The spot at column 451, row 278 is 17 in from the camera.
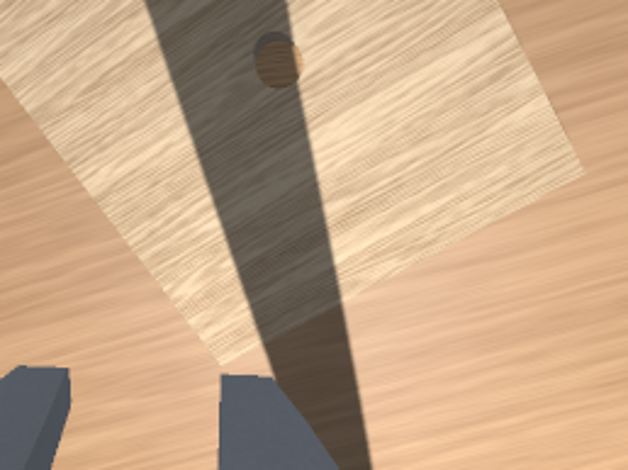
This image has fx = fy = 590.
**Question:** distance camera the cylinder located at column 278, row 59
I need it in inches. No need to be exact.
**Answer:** 12 in

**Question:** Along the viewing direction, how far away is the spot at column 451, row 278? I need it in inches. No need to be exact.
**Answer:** 17 in

